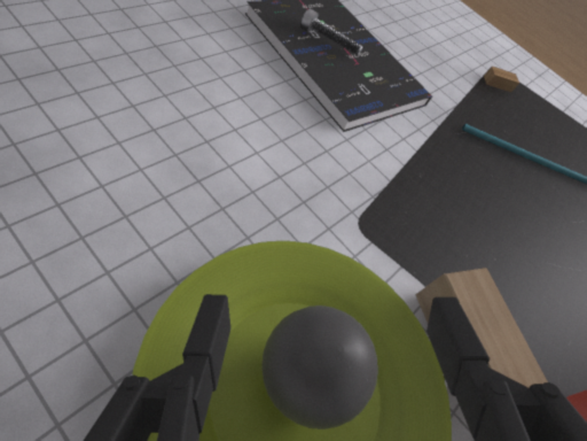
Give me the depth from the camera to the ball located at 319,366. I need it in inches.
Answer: 6.6
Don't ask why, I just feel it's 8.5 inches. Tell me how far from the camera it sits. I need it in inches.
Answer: 6.6
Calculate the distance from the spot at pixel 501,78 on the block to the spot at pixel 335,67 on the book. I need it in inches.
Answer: 8.7
